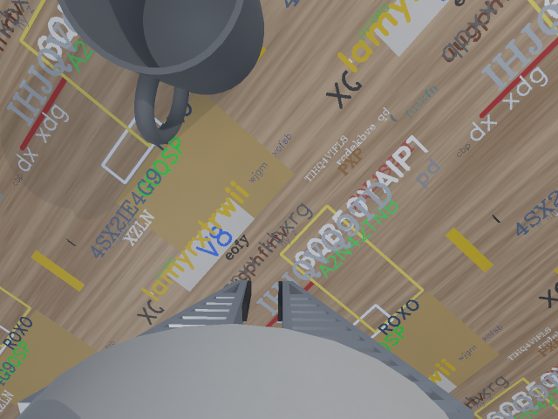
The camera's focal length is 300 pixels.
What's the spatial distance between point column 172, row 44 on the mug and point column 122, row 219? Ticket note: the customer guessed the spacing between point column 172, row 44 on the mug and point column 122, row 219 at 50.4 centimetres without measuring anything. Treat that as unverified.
~14.3 centimetres

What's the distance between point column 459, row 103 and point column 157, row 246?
~26.5 centimetres

